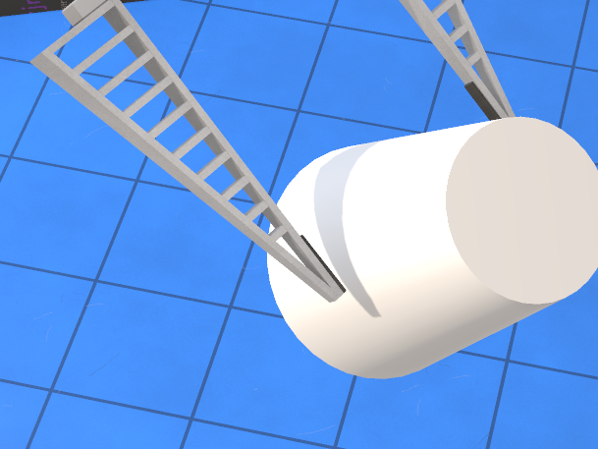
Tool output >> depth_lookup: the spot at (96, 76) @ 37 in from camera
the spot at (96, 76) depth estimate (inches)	37
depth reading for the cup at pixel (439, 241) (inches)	22.8
